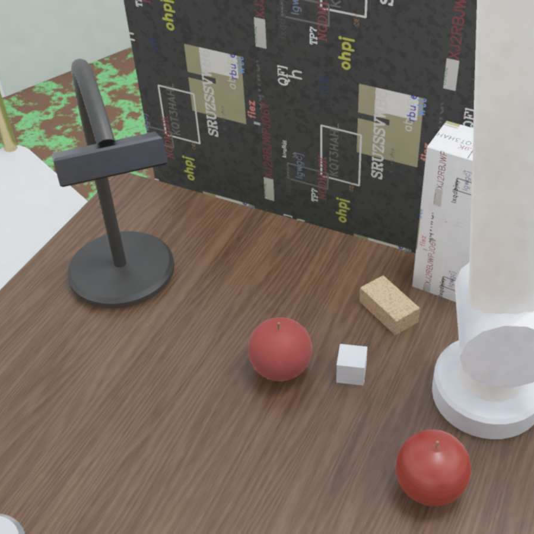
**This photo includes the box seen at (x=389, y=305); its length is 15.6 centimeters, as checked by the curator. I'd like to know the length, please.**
You said it's 15.6 centimeters.

